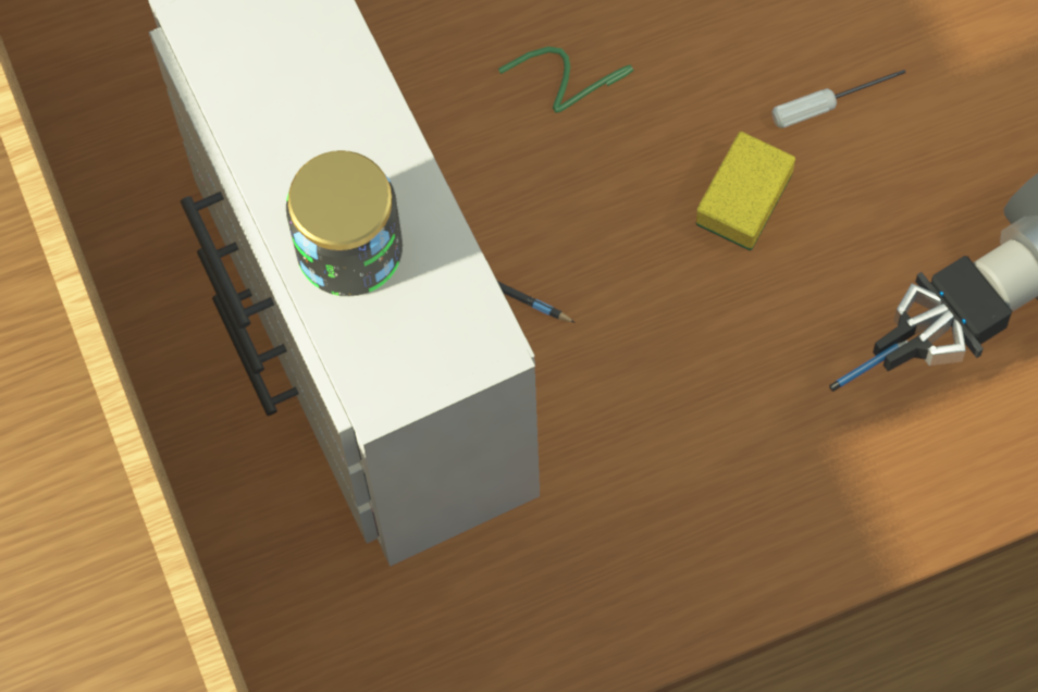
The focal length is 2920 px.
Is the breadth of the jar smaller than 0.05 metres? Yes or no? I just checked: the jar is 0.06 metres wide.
No

